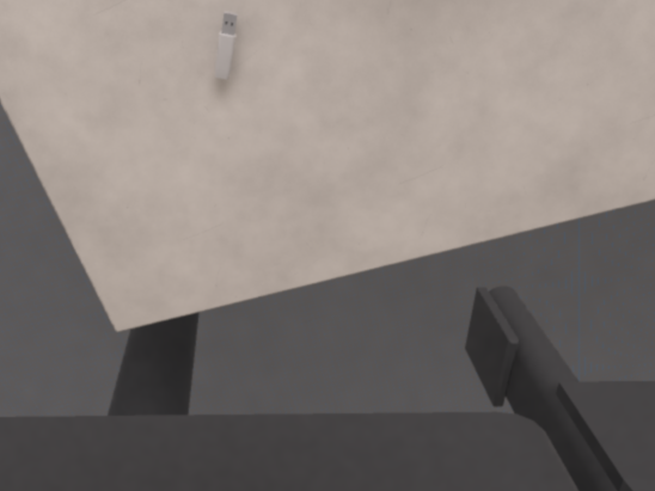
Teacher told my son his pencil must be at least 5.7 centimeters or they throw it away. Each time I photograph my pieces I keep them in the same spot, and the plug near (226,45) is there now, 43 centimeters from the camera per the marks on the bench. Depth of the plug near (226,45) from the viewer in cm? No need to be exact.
43 centimeters

